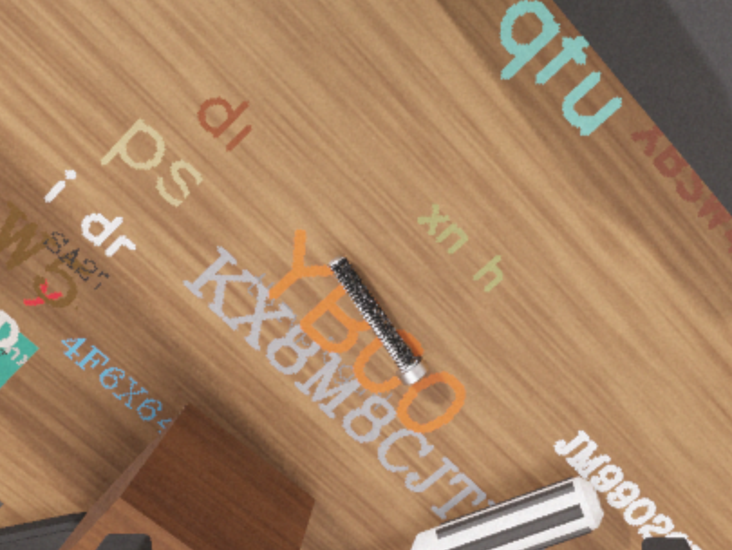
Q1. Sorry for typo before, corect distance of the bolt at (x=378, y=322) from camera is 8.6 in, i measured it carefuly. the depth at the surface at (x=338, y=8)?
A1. ~7.9 in

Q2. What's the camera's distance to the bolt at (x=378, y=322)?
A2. 8.6 in

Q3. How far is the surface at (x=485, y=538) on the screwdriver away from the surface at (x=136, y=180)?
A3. ~5.6 in

